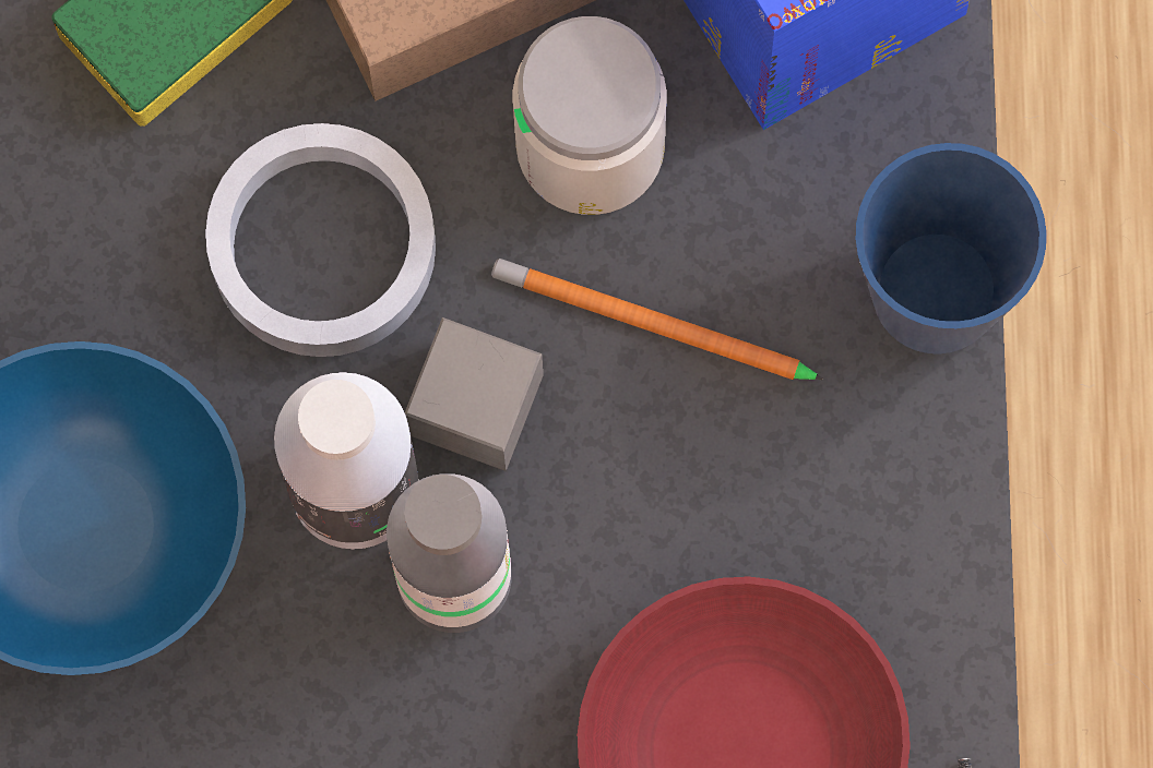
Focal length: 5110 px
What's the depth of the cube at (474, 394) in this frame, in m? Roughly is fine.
2.1
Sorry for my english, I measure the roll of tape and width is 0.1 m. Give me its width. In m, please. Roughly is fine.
0.1
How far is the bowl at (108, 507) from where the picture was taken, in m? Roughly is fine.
2.3
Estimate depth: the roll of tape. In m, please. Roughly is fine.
2.3
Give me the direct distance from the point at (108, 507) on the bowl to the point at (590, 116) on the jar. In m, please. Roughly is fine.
0.3
